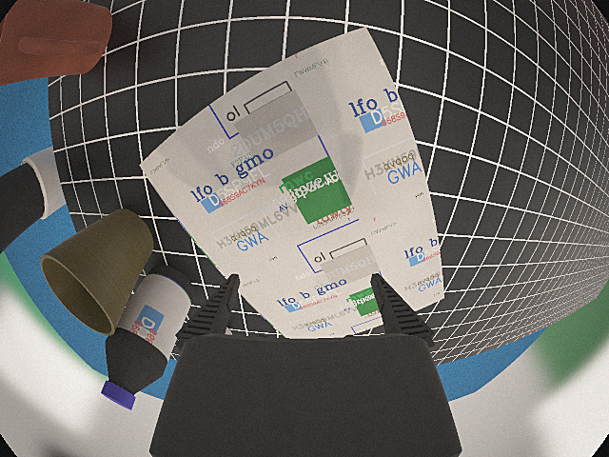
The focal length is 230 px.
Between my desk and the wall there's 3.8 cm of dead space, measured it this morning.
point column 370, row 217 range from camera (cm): 18.6
